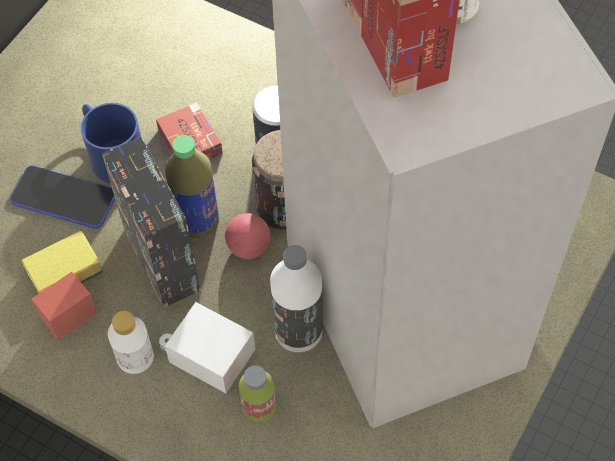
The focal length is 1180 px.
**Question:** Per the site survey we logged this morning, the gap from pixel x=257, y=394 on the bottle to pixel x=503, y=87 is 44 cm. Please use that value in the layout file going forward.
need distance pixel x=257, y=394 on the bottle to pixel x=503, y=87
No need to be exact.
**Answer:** 44 cm.

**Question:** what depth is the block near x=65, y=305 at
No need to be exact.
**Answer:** 119 cm.

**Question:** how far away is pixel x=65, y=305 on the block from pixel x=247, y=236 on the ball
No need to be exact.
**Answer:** 20 cm.

